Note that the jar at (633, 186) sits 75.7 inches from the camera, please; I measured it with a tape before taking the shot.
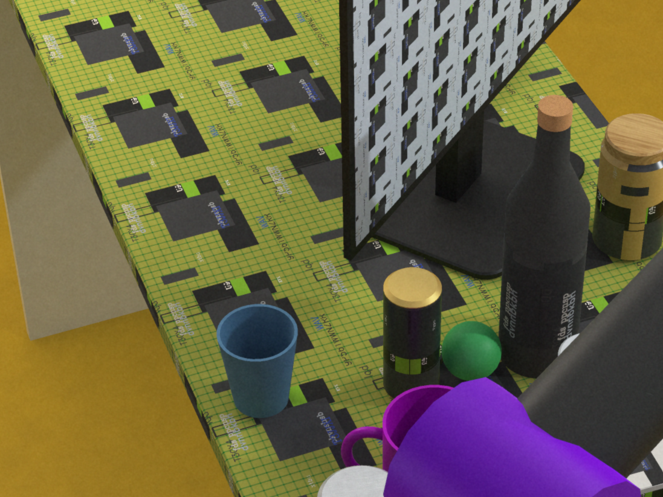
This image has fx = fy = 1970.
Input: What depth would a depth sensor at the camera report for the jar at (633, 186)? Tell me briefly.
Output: The stated value is 75.7 inches.
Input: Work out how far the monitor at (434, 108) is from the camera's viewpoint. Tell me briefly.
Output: 74.2 inches.
